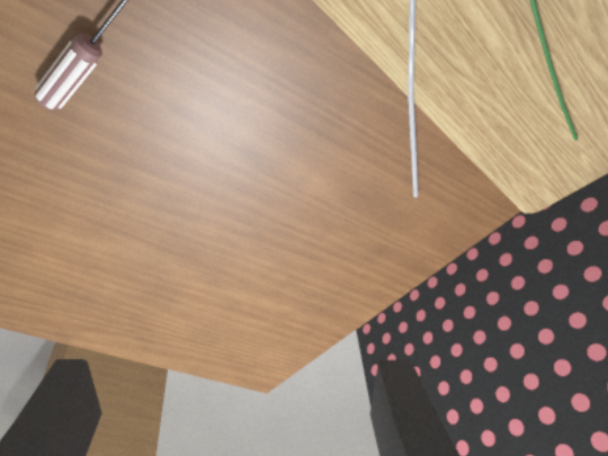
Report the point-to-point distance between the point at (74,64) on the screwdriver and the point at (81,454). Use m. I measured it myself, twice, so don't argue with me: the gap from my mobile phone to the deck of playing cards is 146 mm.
~0.28 meters.
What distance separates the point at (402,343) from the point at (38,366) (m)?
~2 meters.
